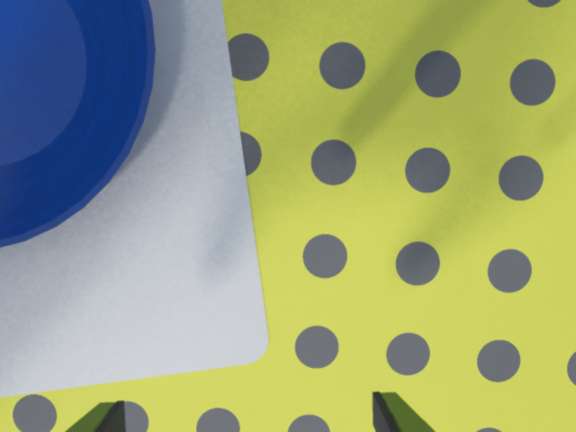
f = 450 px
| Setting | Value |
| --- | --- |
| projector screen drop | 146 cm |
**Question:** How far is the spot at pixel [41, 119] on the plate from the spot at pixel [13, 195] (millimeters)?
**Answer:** Around 36 mm, point to point.

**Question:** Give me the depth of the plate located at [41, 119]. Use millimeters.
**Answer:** The depth is 197 mm.

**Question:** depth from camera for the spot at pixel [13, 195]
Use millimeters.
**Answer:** The spot at pixel [13, 195] sits about 191 mm away.

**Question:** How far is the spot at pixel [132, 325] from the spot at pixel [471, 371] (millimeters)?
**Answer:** 161 mm

